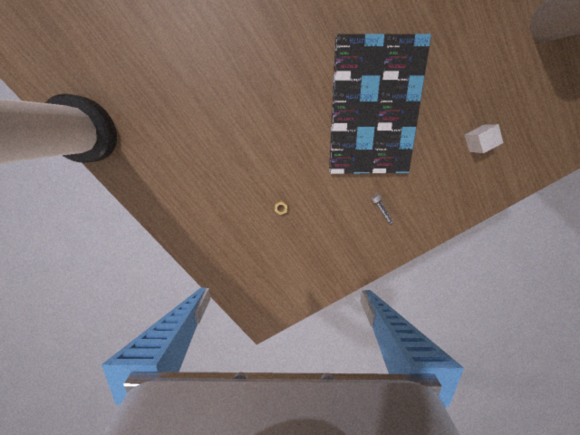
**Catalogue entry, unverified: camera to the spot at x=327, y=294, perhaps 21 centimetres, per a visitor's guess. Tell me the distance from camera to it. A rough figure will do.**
45 centimetres

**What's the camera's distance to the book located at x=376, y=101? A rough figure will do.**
33 centimetres

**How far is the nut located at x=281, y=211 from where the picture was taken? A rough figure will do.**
38 centimetres

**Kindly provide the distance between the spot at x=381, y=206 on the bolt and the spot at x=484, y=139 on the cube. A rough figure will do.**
16 centimetres

